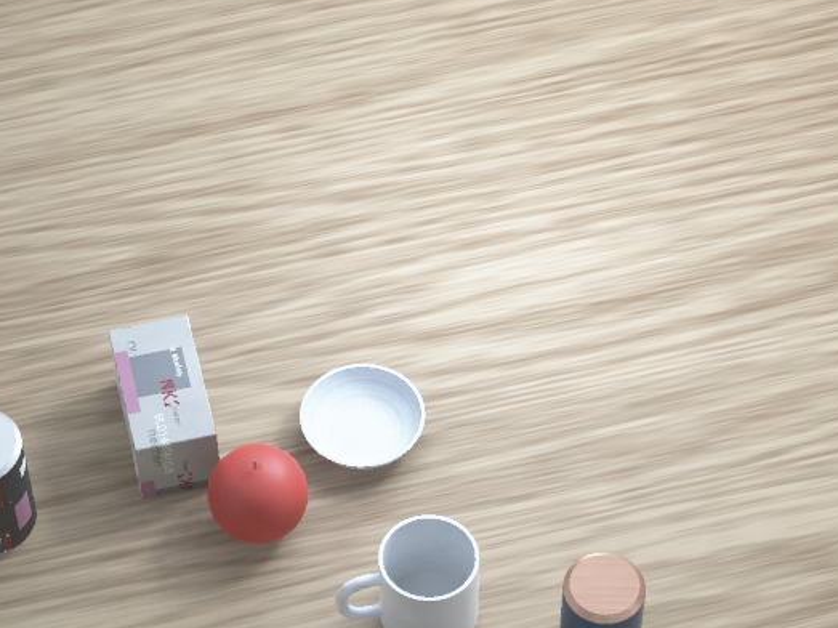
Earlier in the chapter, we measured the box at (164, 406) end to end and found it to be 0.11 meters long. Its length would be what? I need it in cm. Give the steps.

Physical size = 11.0 cm (given)
Answer: 11.0 cm
